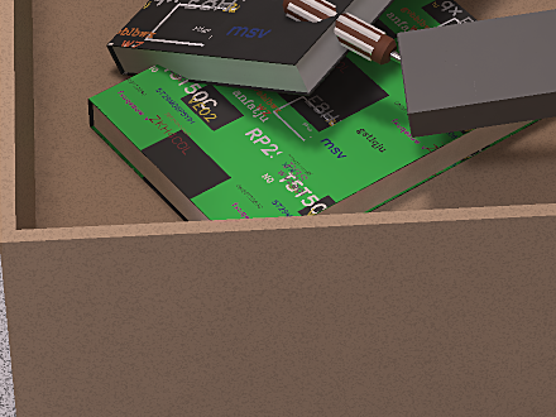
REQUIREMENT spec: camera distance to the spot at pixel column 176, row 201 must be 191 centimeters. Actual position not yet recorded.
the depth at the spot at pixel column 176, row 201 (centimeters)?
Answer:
176
